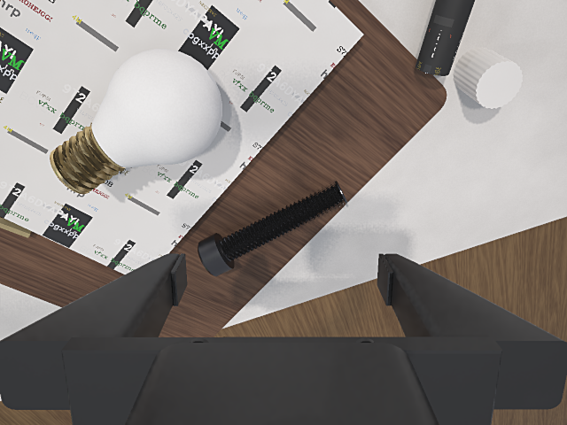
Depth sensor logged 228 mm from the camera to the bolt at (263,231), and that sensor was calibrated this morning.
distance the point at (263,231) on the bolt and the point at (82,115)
I get 94 mm.
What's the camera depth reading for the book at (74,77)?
180 mm from the camera.
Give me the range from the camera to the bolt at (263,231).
228 mm, going by the figure you gave.
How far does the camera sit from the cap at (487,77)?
The camera is 194 mm from the cap at (487,77).
